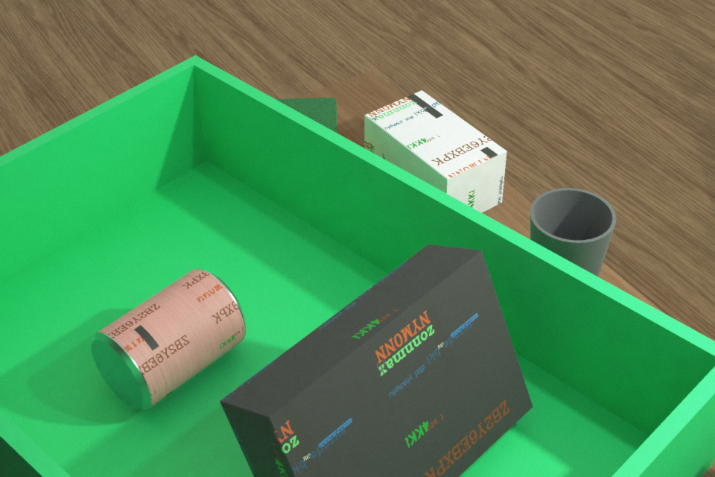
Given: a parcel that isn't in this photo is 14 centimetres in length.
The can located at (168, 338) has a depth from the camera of 88.5 centimetres.
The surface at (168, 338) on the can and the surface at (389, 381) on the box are 20.4 centimetres apart.
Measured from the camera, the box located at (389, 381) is 77.7 centimetres away.
